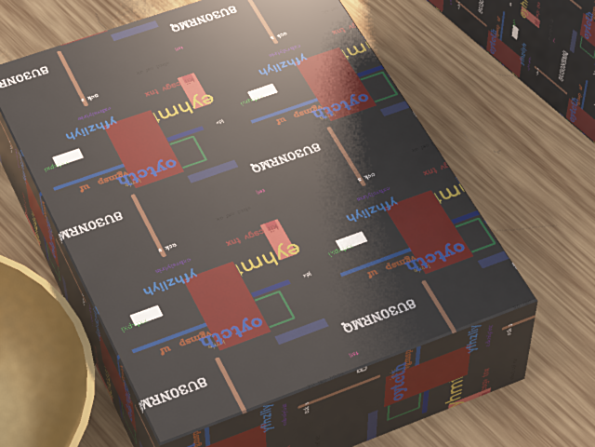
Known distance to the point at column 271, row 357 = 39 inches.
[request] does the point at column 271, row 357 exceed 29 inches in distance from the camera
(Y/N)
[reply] Y.
